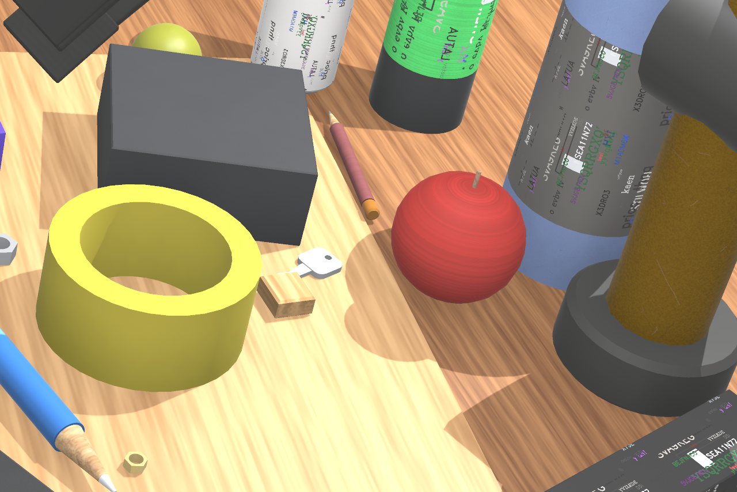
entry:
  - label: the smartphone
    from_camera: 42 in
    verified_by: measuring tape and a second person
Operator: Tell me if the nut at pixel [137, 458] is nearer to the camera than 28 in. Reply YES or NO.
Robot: NO.
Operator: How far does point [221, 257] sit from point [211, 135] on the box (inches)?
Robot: 4 in.
